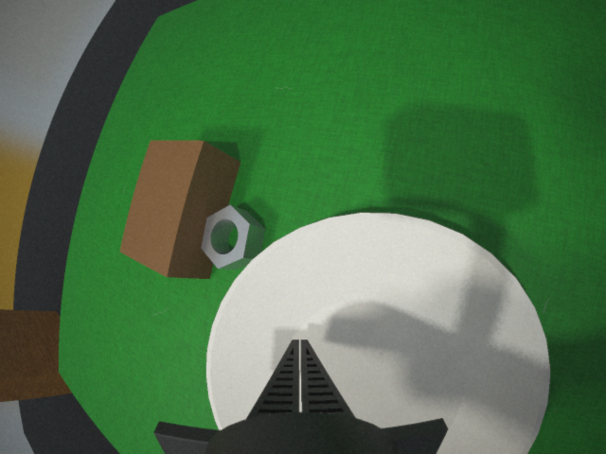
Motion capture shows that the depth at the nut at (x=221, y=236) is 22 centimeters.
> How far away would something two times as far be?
44 centimeters
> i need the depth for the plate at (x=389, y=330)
16.4 centimeters
